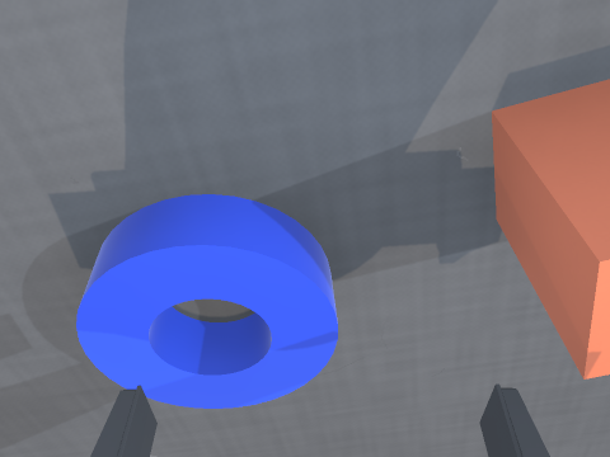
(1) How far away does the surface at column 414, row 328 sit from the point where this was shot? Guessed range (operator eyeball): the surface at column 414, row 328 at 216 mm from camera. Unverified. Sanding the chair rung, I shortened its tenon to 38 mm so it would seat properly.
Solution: The camera is 167 mm from the surface at column 414, row 328.
